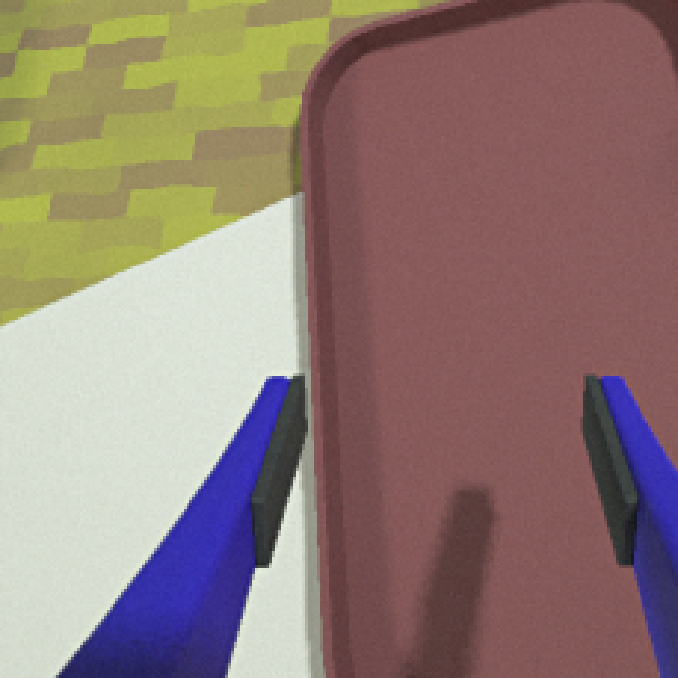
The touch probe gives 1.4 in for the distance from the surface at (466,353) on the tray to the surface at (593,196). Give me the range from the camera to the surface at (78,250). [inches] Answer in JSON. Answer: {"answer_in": 7.3}
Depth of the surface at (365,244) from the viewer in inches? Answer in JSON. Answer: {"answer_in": 6.1}
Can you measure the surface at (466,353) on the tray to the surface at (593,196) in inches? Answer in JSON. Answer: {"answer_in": 1.4}
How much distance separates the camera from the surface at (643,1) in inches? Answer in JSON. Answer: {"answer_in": 5.5}
